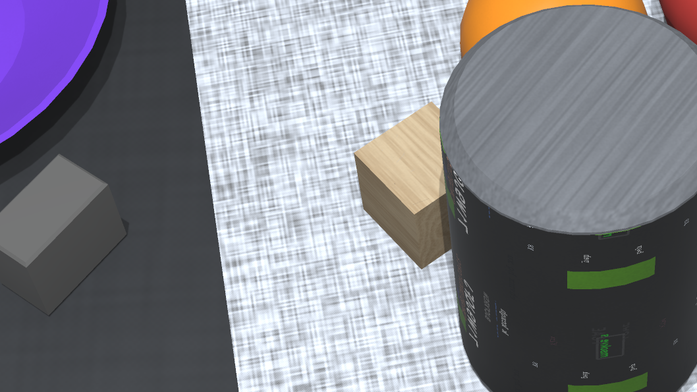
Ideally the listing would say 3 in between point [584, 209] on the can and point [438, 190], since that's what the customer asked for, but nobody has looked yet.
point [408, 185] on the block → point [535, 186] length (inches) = 4
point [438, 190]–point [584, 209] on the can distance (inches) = 4
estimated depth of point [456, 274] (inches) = 20
